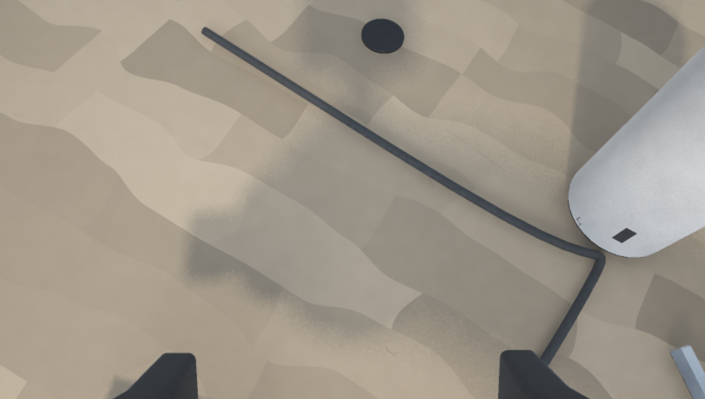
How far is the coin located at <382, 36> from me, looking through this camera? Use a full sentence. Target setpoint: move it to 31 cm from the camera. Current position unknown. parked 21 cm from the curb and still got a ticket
In camera coordinates, the coin located at <382, 36> has a depth of 29.3 cm.
